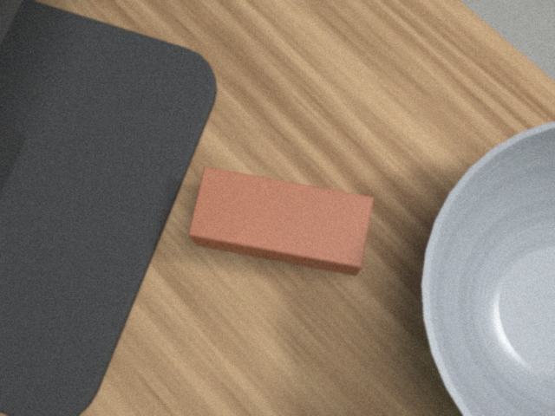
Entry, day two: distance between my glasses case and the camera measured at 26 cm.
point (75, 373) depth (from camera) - 31 cm
